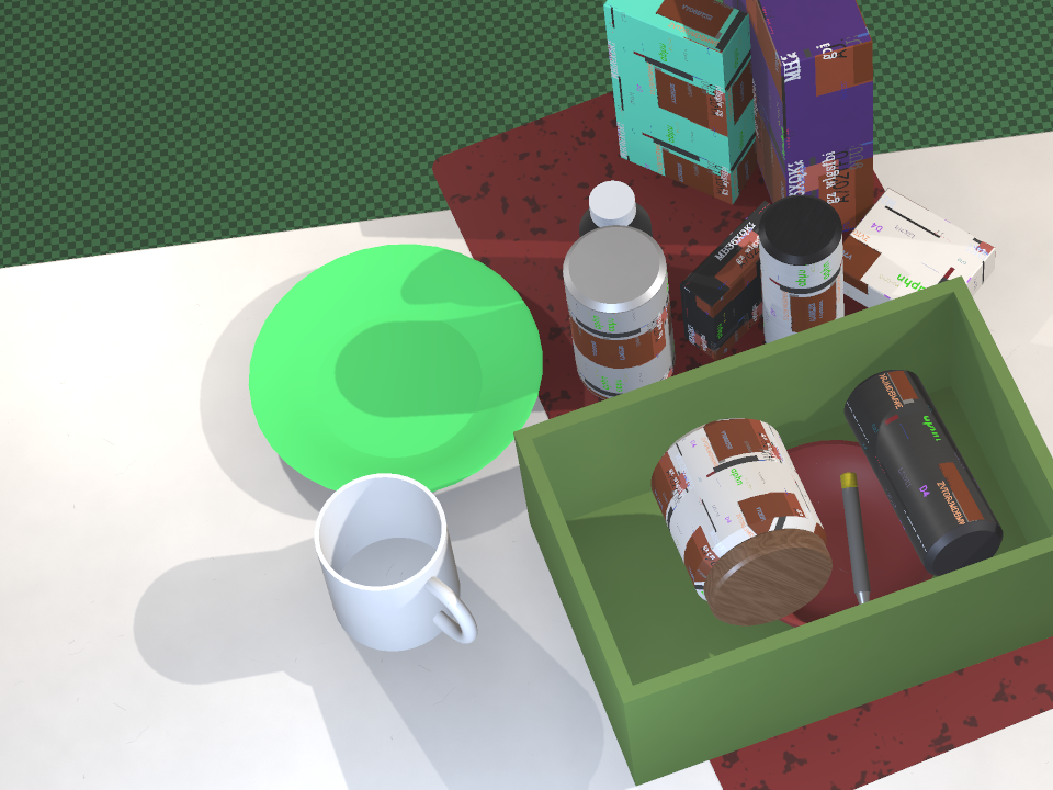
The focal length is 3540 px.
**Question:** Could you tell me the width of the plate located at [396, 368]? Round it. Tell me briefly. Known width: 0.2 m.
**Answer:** 0.2 m wide.

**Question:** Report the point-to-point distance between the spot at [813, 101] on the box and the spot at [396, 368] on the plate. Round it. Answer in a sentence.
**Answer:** I get 0.3 m.

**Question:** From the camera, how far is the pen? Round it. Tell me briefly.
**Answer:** 2.3 m from the camera.

